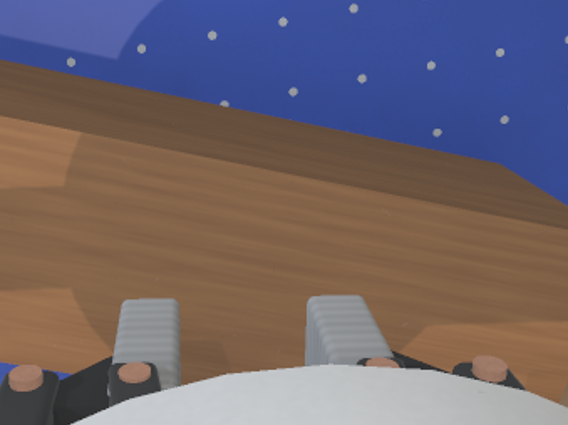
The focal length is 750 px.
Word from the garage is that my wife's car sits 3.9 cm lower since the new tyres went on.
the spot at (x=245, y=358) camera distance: 17.9 cm
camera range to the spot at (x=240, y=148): 17.7 cm
